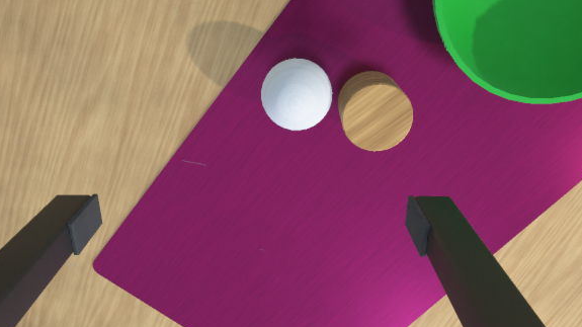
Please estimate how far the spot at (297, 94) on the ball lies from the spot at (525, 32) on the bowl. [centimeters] Roughly 14.3 cm in a straight line.
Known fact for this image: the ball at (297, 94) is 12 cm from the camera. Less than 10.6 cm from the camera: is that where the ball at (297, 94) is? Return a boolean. False
